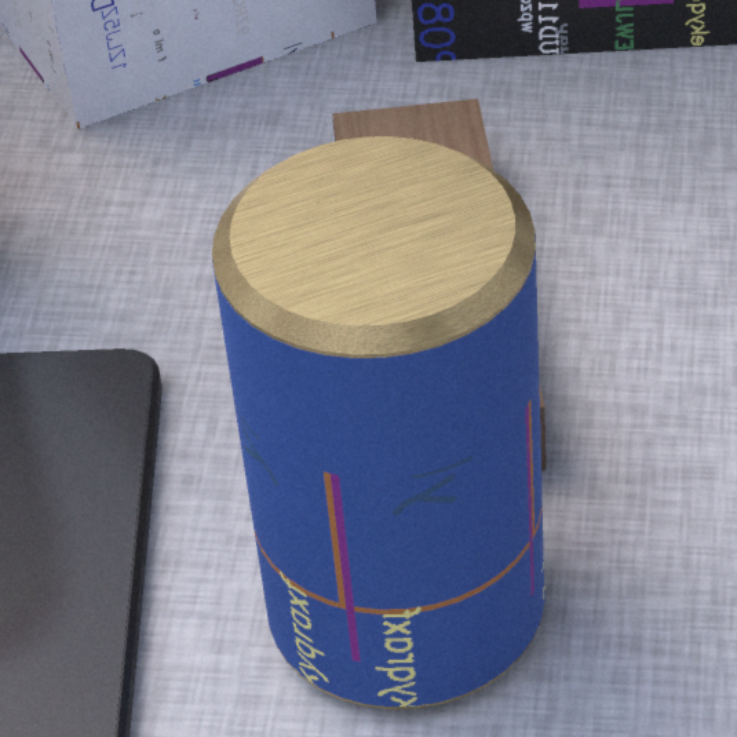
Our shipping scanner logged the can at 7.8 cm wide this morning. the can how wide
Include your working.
Real span = 7.8 cm (as stated)
So the width is 7.8 cm.
